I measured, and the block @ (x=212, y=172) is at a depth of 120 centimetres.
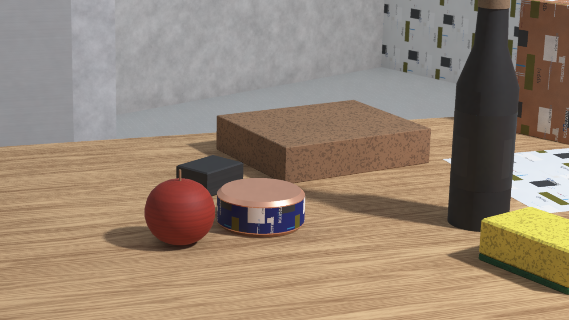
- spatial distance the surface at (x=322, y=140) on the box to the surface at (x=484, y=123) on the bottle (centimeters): 22.1
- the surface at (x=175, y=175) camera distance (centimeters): 127.3
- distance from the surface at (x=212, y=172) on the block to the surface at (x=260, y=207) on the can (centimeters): 12.8
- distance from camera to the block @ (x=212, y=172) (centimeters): 120
